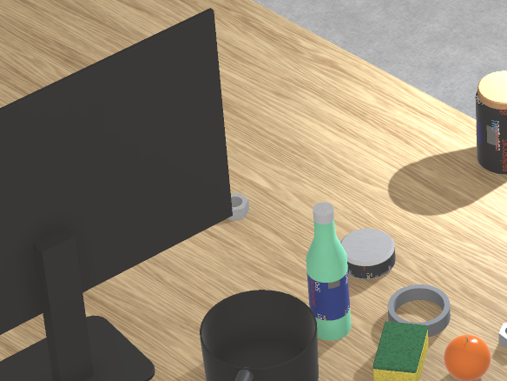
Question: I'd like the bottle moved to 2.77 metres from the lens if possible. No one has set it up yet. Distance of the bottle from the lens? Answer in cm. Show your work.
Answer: True size ≈ 5.8 cm
Opposite edges: (307, 272), (347, 269)
Apparent size = √((347 − 307)² + (272 − 269)²) = 40 px
Focal length ≈ 3180 px
Distance from the camera = focal length × true size ÷ apparent size = 3180 × 5.8 ÷ 40 = 461.1 cm
